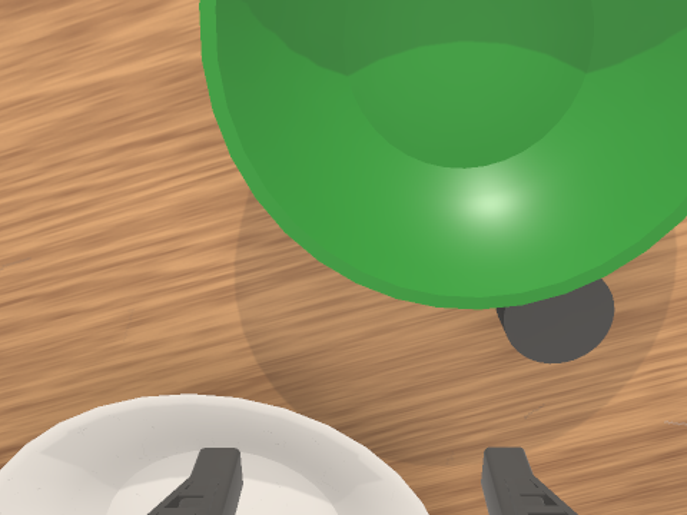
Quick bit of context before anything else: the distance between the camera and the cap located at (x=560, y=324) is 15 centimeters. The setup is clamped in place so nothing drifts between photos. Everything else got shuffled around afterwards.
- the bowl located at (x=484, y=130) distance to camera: 14 centimeters
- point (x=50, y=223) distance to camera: 16 centimeters
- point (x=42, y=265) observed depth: 16 centimeters
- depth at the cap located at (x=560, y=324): 15 centimeters
